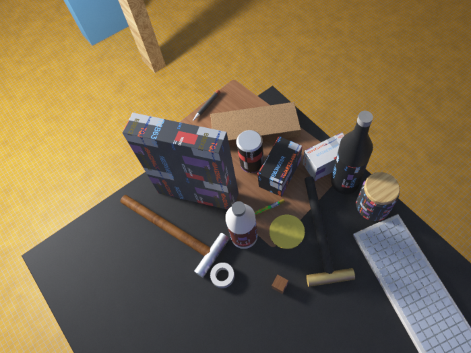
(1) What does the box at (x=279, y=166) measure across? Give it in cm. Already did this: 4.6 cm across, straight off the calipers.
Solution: 4.6 cm
